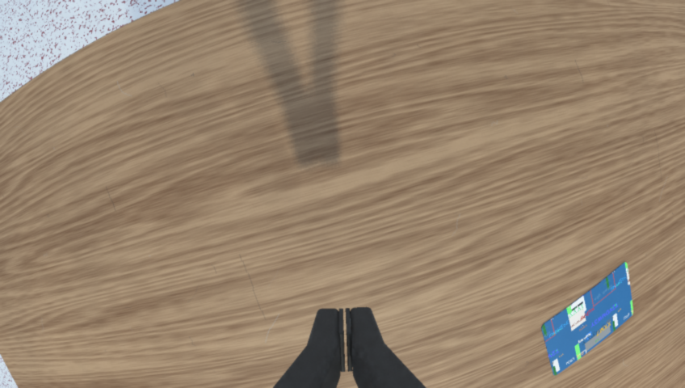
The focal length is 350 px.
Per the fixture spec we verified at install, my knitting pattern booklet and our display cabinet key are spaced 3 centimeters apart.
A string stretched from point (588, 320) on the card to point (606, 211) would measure 8 centimeters.
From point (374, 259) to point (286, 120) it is 9 centimeters.
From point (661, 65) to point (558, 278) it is 19 centimeters.
